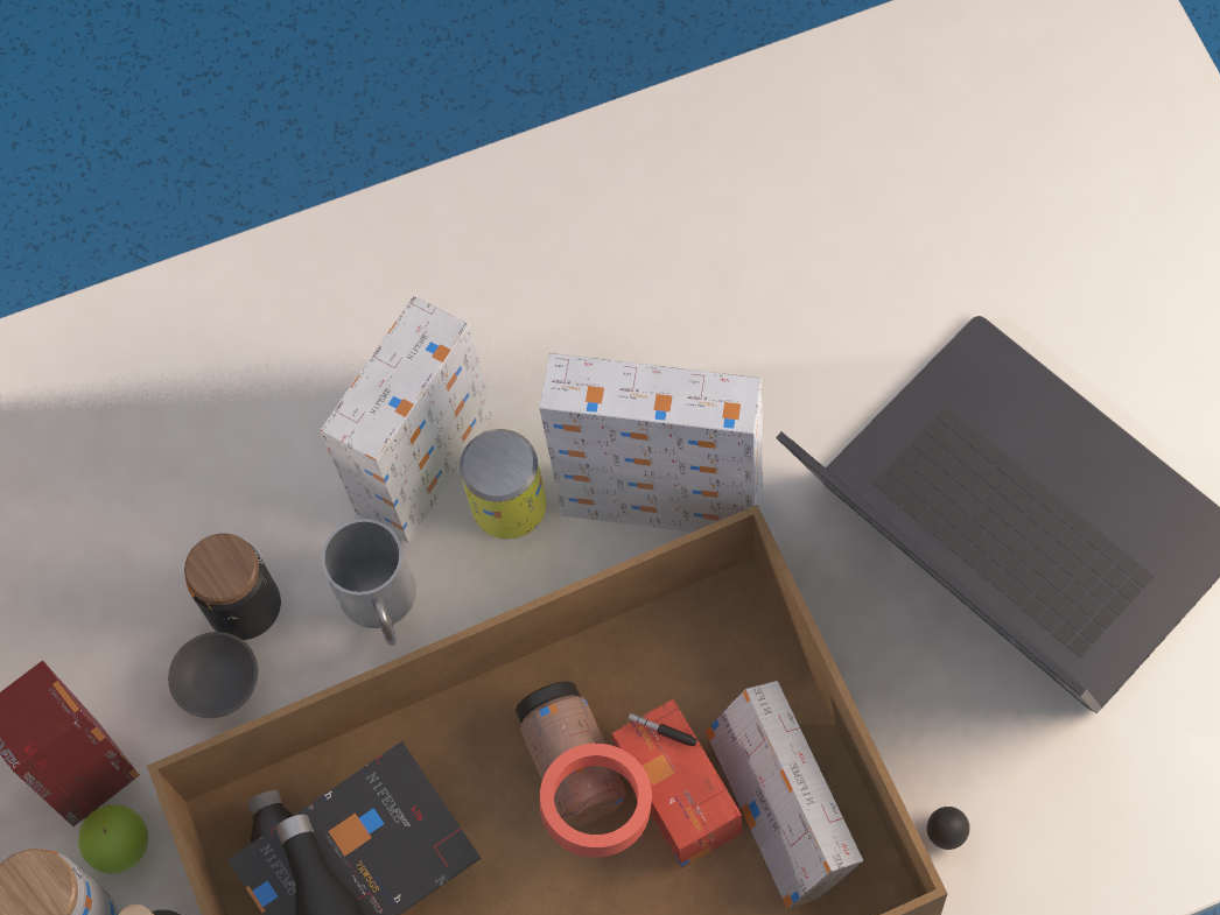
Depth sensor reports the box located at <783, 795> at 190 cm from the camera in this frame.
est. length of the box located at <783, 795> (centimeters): 16
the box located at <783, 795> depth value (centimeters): 190
